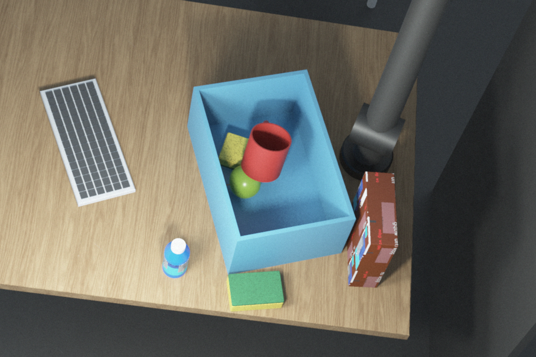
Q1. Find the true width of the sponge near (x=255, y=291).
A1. 0.08m

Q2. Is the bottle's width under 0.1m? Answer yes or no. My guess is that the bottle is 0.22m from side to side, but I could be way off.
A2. yes

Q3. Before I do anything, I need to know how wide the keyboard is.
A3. 0.13m

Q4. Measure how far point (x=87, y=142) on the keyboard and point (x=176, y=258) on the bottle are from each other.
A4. 0.37m

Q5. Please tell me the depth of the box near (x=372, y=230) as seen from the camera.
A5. 2.74m

